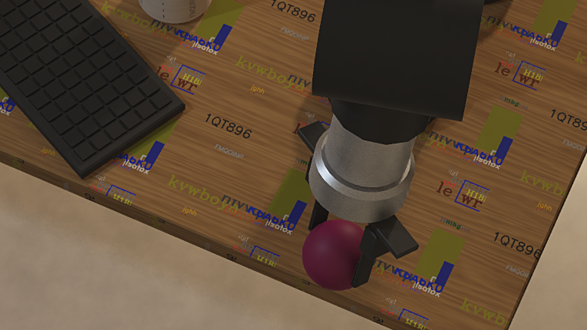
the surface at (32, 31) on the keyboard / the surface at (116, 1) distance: 0.1 metres.
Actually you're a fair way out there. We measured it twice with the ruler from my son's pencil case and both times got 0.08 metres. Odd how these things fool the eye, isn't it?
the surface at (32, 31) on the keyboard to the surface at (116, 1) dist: 0.08 metres.
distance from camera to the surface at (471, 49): 1.06 metres.
